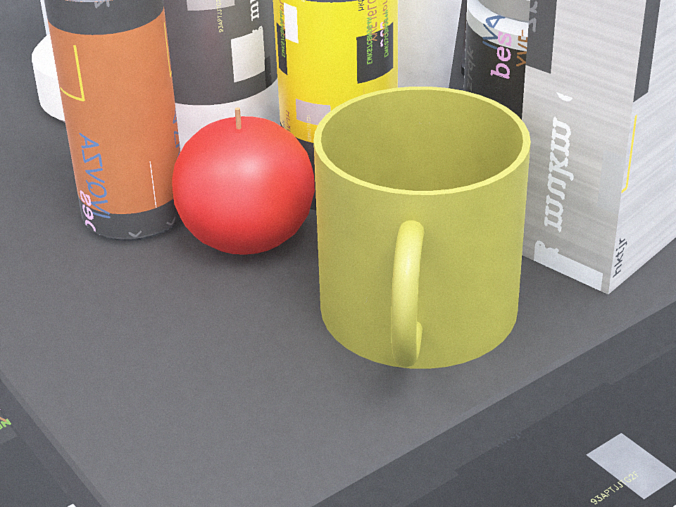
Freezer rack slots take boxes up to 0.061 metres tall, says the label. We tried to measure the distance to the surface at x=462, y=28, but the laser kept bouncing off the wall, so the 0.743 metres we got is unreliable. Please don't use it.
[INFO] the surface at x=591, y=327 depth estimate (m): 0.547
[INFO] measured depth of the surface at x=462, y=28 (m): 0.802
